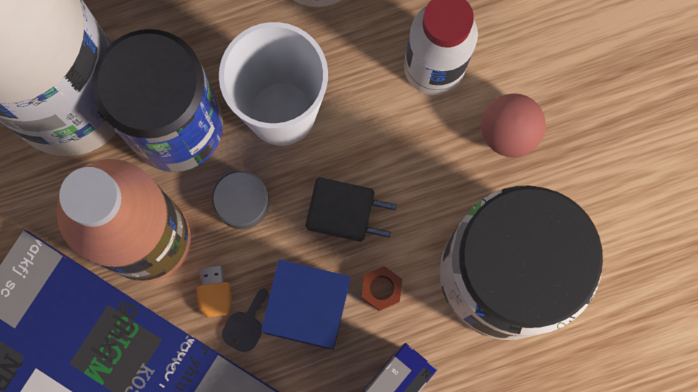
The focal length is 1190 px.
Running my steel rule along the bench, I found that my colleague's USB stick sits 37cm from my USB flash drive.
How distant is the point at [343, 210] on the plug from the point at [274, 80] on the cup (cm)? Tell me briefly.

My estimate is 10.2cm.

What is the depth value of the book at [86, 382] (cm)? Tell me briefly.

About 77.8cm.

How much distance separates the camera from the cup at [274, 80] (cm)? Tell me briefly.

Roughly 81.2cm from the viewpoint.

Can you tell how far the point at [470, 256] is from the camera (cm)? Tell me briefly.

The depth is 69cm.

